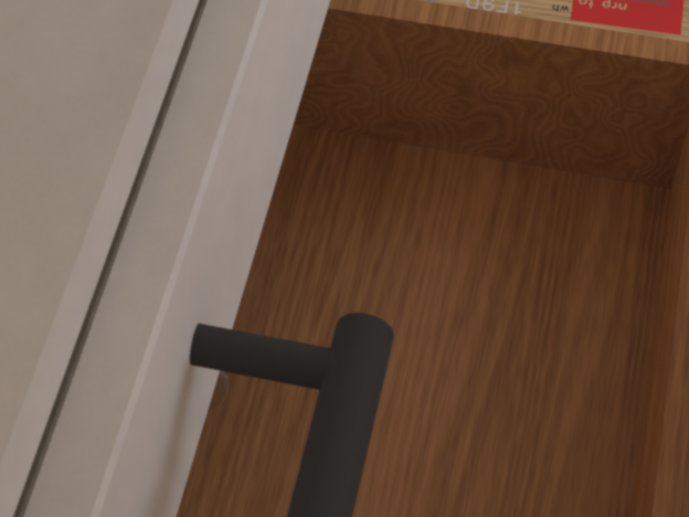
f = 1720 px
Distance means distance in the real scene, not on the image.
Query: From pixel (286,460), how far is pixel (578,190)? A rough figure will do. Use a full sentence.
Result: The Euclidean distance from pixel (286,460) to pixel (578,190) measures 12 cm.
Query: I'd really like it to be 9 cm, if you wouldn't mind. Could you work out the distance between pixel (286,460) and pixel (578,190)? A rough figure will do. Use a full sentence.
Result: The segment joining pixel (286,460) and pixel (578,190) has a length of 12 cm.
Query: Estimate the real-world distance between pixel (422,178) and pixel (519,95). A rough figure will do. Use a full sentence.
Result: The vector from pixel (422,178) to pixel (519,95) has a length of 4 cm.
